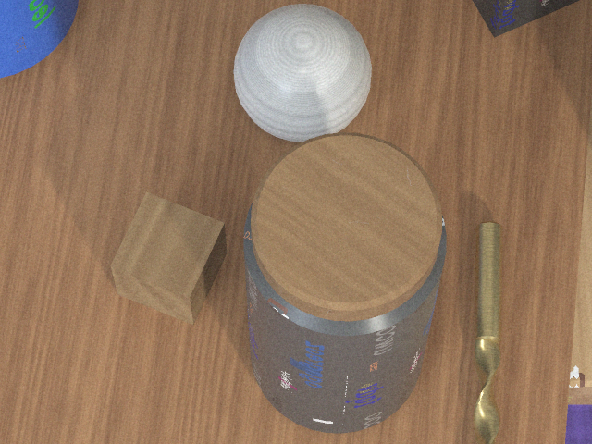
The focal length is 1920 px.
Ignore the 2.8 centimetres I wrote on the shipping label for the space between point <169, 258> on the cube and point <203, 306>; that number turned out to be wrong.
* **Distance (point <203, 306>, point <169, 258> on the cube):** 3.7 centimetres.
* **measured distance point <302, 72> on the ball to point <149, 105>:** 8.5 centimetres.
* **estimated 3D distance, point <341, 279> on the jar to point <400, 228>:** 2.7 centimetres.
